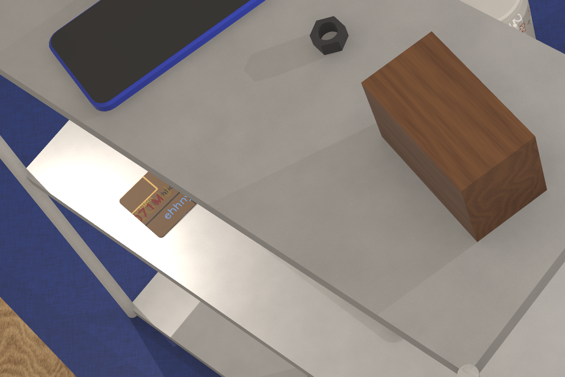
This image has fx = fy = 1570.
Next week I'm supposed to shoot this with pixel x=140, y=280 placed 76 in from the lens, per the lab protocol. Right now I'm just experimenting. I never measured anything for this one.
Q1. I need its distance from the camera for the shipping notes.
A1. 60.9 in.

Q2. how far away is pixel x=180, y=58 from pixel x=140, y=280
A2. 23.9 in.

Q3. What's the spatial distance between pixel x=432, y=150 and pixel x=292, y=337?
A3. 14.4 in.

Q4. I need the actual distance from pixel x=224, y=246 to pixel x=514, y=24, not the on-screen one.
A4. 15.1 in.

